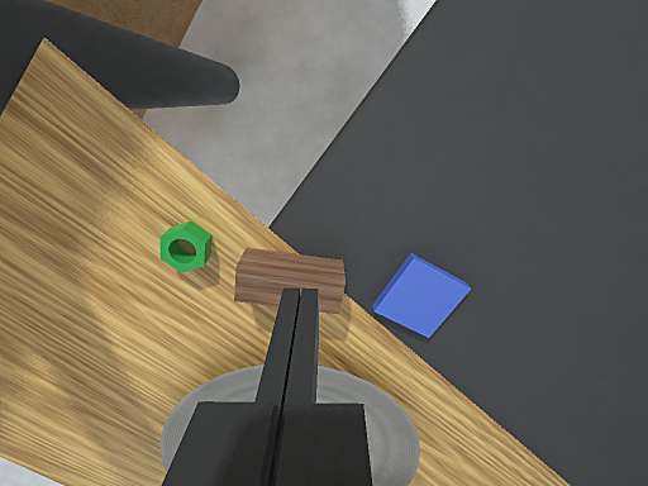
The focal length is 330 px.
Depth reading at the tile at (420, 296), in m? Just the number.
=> 0.27
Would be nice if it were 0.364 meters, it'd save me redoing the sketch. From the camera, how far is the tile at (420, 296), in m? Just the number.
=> 0.27
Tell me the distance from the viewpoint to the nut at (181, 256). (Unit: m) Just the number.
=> 0.253
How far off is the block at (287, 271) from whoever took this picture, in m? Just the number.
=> 0.234
